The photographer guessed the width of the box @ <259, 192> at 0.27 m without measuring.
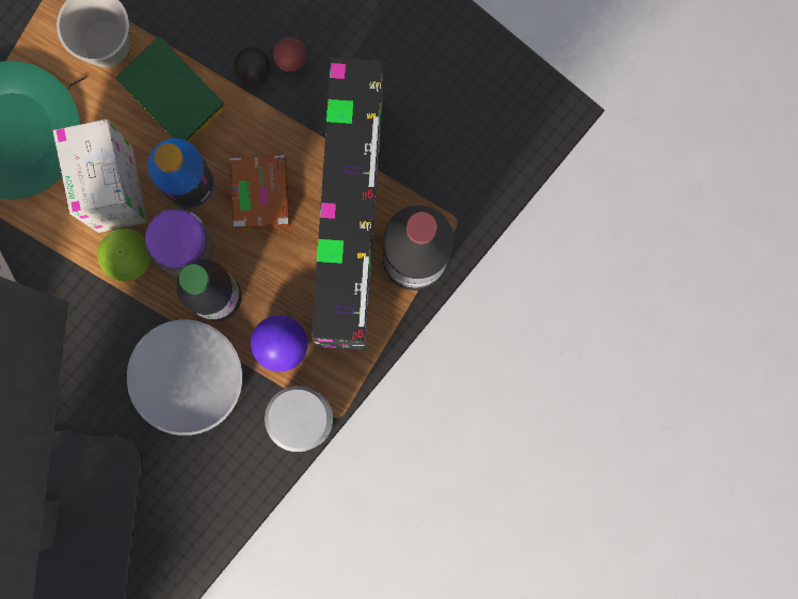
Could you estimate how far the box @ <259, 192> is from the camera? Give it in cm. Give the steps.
Physical size ≈ 6.5 cm
Endpoints: (231, 194), (287, 191)
Apparent size = √((287 - 231)² + (194 - 191)²) = 56 px
Focal length ≈ 1520 px
Depth = focal length × physical size / apparent size = 1520 × 6.5 / 56 = 176.4 cm
